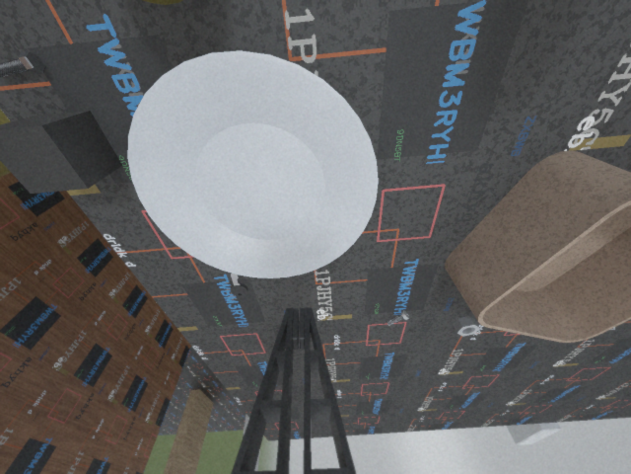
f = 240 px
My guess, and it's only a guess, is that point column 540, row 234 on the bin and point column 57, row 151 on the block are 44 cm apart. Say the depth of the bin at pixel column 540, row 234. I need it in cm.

I'd estimate 17.9 cm.

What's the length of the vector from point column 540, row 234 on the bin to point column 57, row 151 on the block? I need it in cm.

Somewhere around 32.2 cm.

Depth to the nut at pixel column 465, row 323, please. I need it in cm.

Looks like 32.4 cm.

